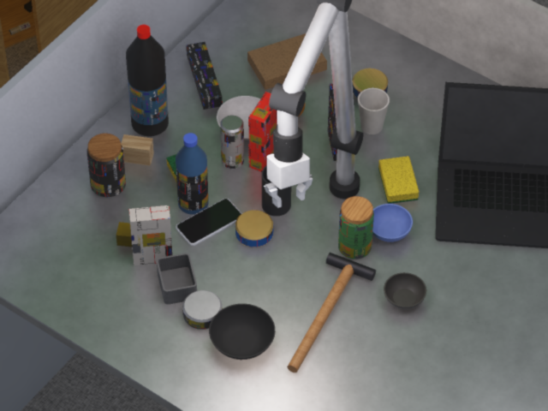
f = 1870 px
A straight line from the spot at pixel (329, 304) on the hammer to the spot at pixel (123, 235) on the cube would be 1.6 feet long.
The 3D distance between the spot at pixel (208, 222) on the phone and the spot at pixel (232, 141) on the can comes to 0.6 feet.
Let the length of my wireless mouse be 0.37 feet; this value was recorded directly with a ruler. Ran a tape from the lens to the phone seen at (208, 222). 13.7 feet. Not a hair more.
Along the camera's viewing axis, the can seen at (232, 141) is 13.8 feet out.
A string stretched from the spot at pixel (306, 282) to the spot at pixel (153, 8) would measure 2.6 feet.
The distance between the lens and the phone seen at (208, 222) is 13.7 feet.
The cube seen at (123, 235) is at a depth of 13.5 feet.
